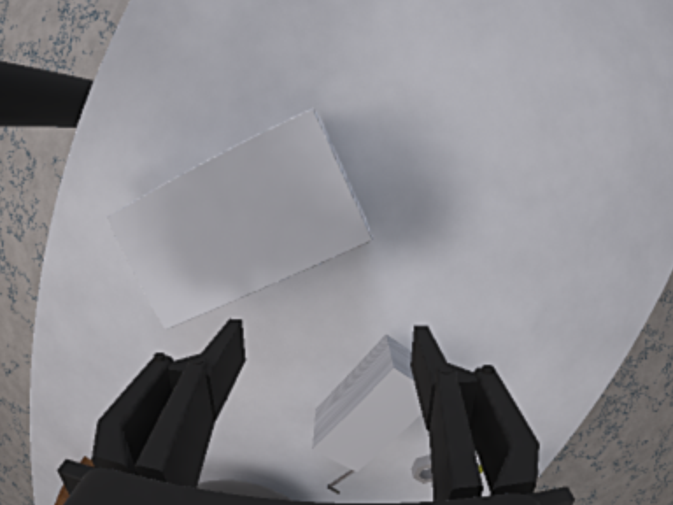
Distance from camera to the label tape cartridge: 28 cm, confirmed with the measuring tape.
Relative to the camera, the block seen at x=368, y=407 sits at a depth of 27.9 cm.
